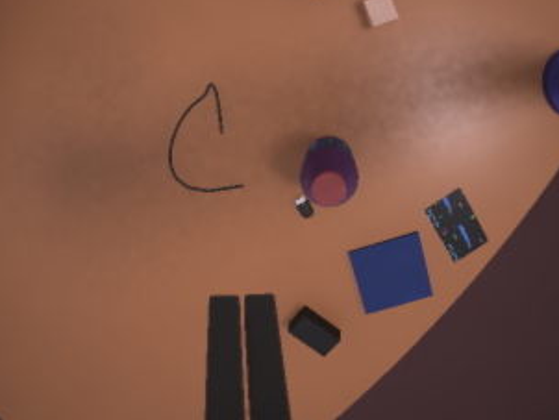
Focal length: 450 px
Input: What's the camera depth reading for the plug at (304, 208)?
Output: Around 21.7 inches.
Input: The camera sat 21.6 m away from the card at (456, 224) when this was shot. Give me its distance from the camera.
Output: I think there's been a mix-up: it looks like 21.6 inches, not 21.6 m.
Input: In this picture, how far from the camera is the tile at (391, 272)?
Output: Around 22.4 inches.
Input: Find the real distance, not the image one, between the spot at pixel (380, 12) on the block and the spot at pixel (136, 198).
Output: Around 15.3 inches.
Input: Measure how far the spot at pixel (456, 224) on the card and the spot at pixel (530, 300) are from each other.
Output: Around 48.5 inches.
